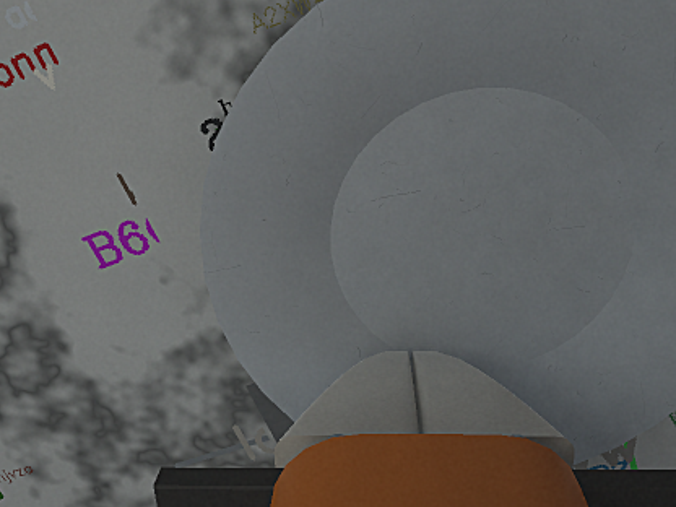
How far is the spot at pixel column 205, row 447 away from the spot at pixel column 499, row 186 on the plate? 122 millimeters
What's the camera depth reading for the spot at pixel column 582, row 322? 173 millimeters
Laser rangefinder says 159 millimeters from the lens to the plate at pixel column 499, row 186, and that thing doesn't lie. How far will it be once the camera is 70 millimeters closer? 89 millimeters
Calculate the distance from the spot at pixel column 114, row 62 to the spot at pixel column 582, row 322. 140 millimeters
